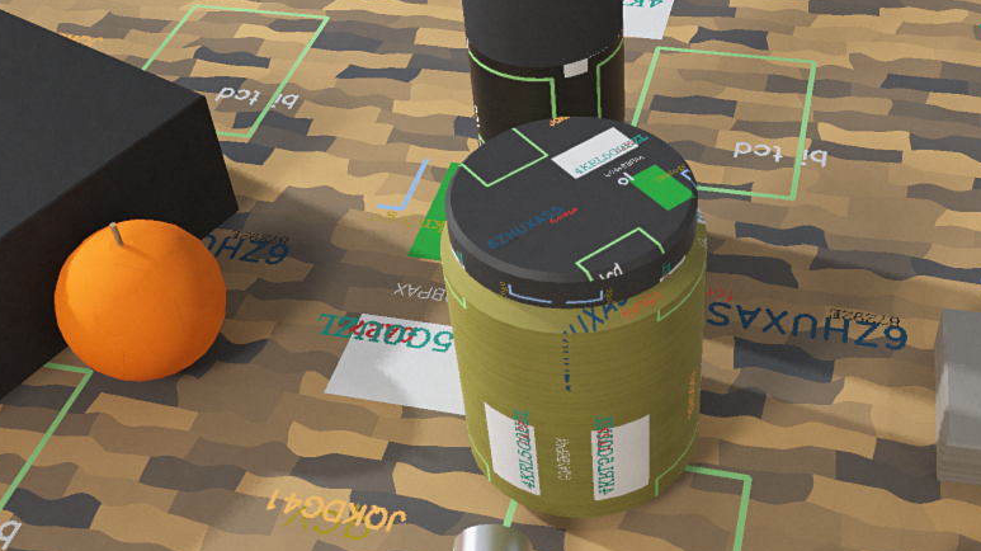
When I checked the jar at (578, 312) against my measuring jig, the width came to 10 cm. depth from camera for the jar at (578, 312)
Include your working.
Physical span = 10.0 cm, as given
Opposite edges: (451, 317), (703, 317)
Apparent span = 703 - 451 = 252 px
Focal length ≈ 1250 px
Depth = focal length × physical span / apparent span = 1250 × 10.0 / 252 = 49.6 cm
